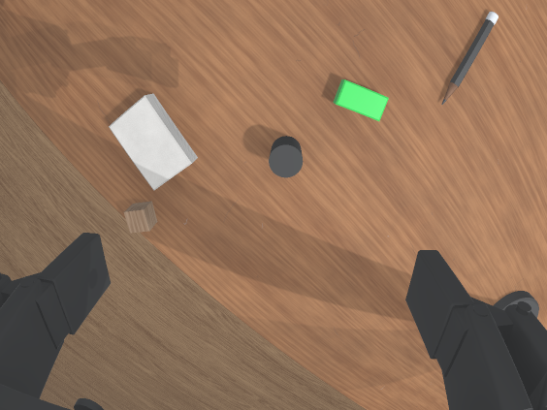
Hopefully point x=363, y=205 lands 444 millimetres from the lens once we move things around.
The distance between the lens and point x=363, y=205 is 340 millimetres.
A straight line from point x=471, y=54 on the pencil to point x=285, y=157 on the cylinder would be 207 millimetres long.
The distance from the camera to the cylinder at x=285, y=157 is 283 millimetres.
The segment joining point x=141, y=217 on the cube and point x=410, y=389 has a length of 457 millimetres.
